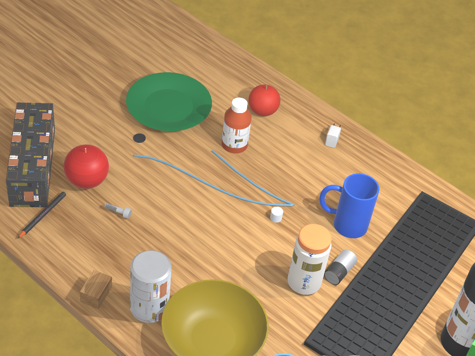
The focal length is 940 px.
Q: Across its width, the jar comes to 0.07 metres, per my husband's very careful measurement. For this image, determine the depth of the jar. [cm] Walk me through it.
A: Real size = 7.0 cm (given)
Edges: (293, 255), (326, 263)
Apparent size = sqrt((326 - 293)^2 + (263 - 255)^2) = 34 px
Distance from the camera = focal length * real size / apparent size = 940 * 7.0 / 34 = 193.5 cm
